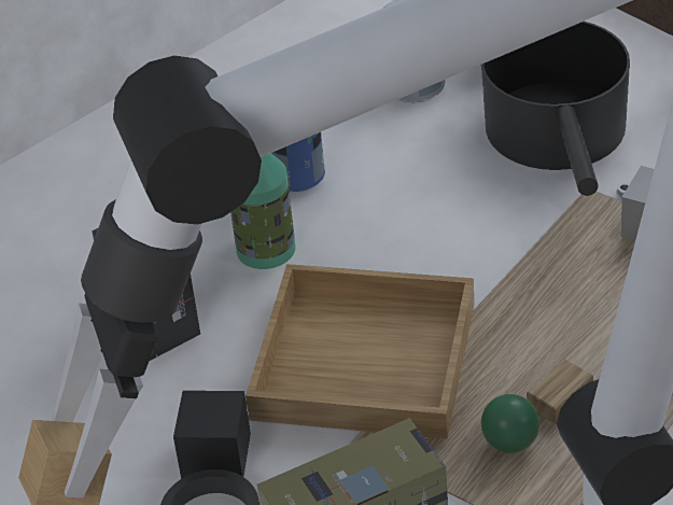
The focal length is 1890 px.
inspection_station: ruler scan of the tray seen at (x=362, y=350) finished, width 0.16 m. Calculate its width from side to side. 0.16 m
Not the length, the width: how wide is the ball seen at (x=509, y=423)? roughly 0.04 m
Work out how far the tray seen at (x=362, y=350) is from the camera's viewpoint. roughly 1.52 m
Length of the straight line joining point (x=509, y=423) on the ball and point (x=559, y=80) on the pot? roughly 0.47 m
